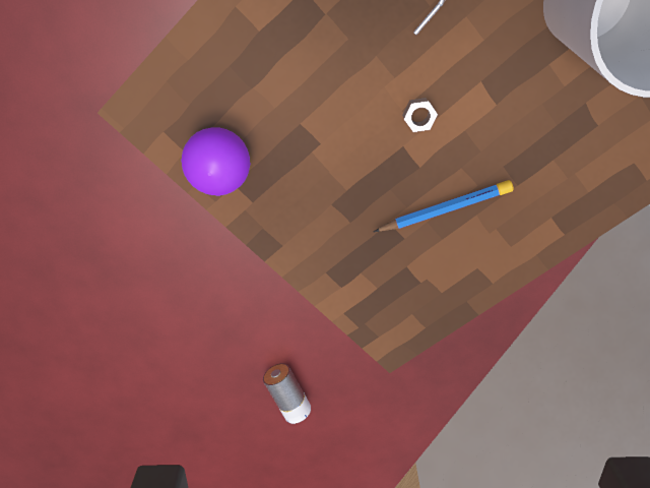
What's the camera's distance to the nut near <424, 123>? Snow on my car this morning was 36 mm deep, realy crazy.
355 mm

